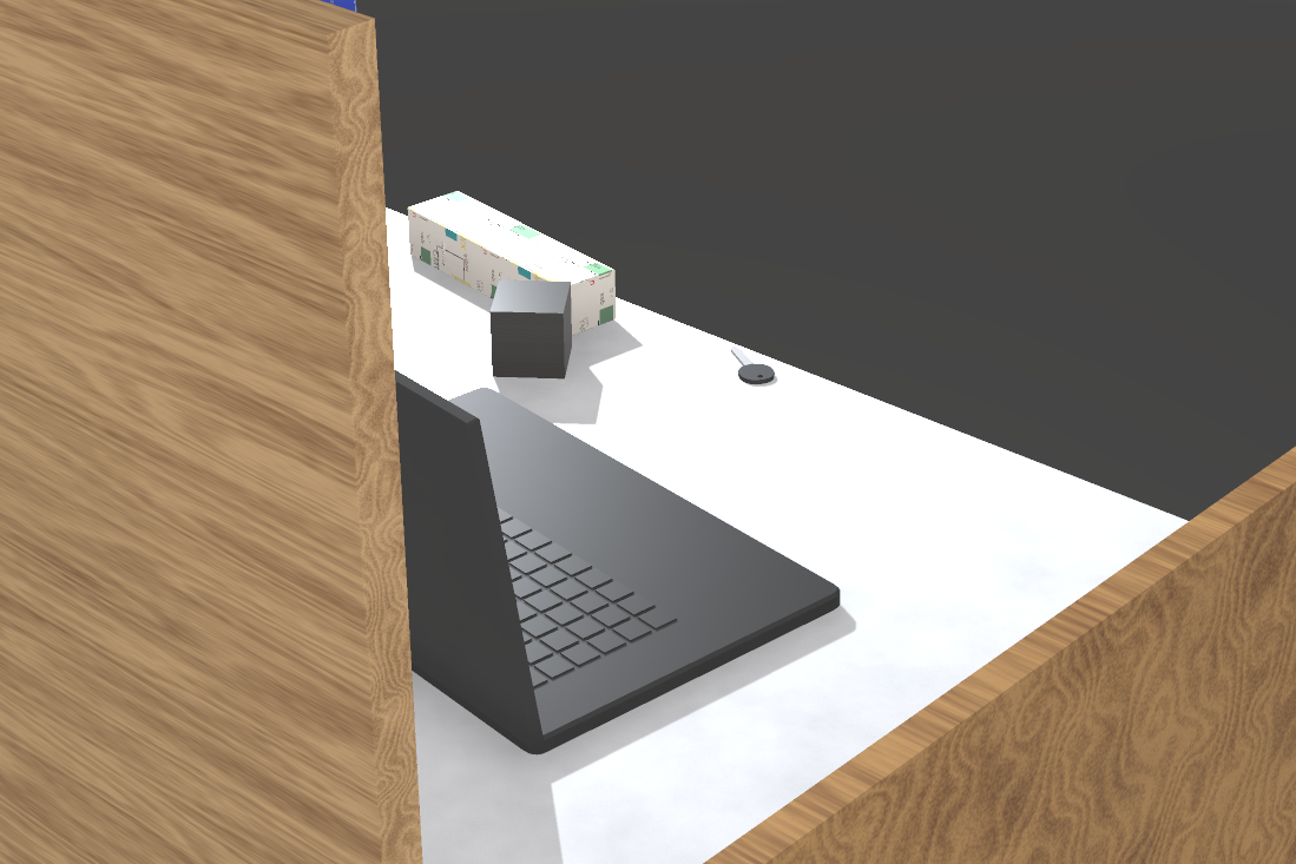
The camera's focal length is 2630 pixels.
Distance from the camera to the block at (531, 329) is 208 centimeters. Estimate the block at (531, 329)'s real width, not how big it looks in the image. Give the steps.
Depth ≈ 208.0 cm (your figure)
Endpoints: (491, 328), (571, 328)
Apparent size = 571 - 491 = 80 px
Real size = depth × apparent size / focal length = 208.0 × 80 / 2630 = 6.3 cm
